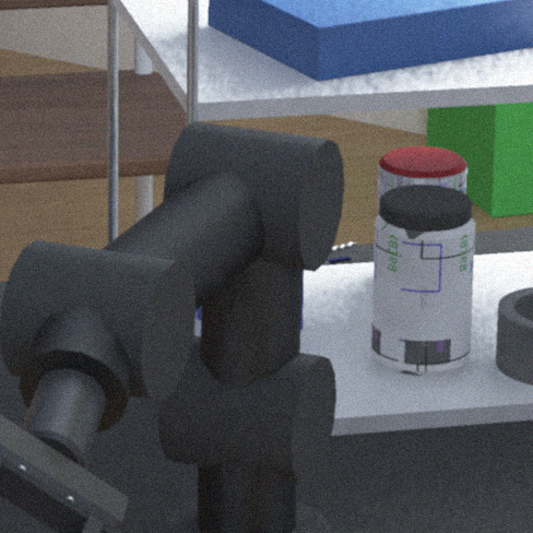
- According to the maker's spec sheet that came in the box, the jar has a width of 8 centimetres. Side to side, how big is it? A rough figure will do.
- 8 centimetres
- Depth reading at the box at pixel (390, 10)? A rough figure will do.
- approximately 239 centimetres
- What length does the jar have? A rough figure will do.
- approximately 16 centimetres
